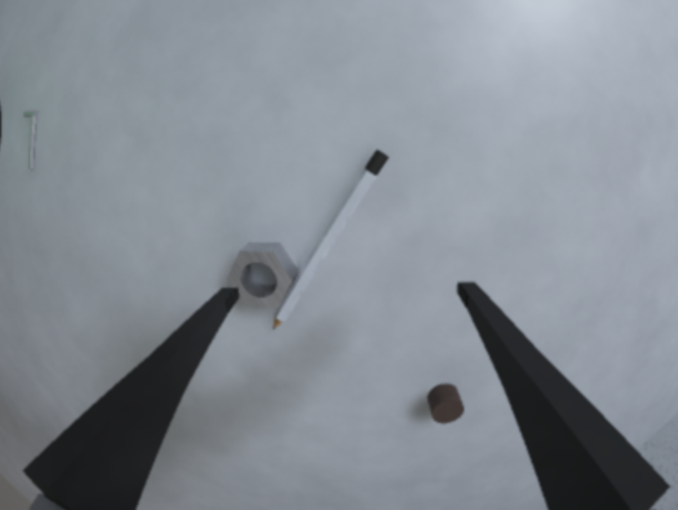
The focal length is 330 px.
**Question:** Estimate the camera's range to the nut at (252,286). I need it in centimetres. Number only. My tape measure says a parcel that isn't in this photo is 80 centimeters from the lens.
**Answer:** 22.2

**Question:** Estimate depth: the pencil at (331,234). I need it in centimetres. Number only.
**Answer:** 20.8

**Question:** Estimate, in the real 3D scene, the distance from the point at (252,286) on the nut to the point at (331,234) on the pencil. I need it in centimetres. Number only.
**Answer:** 6.5

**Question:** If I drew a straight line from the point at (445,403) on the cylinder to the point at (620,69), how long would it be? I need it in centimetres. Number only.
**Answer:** 29.9

